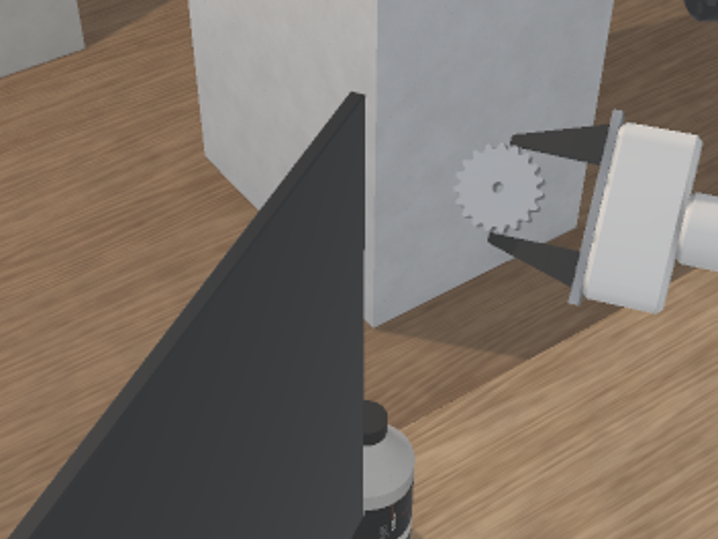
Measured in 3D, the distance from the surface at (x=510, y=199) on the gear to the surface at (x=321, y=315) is 0.173 m.
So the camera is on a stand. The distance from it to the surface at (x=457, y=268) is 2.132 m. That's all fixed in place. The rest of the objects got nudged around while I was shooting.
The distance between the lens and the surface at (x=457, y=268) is 2.132 m.
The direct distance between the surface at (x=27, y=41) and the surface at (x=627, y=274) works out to 2.139 m.
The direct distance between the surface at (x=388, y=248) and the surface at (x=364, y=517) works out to 1.144 m.
